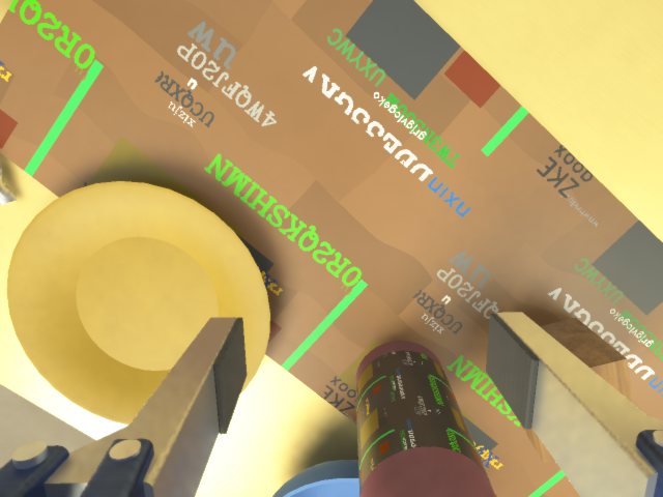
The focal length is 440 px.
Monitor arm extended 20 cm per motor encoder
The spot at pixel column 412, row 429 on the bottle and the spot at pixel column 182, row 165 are 21.2 cm apart.
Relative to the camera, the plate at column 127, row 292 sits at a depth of 30.6 cm.
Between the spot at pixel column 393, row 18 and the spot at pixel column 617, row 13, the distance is 13.2 cm.
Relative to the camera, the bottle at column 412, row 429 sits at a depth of 22.1 cm.
